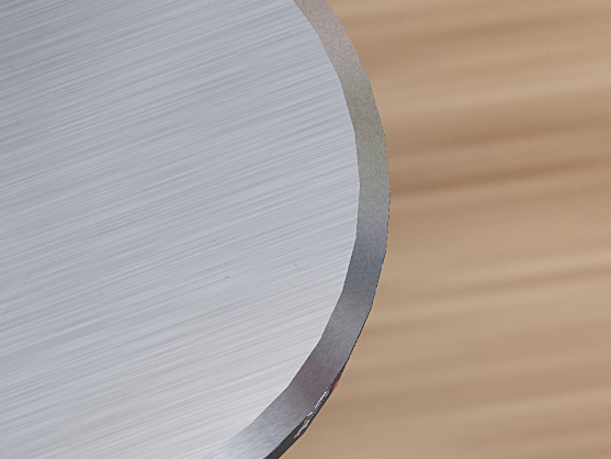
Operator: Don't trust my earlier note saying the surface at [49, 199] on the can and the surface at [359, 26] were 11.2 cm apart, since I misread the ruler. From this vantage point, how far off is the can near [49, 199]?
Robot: roughly 34.8 cm
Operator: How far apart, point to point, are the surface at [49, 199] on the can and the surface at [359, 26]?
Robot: roughly 6.1 cm
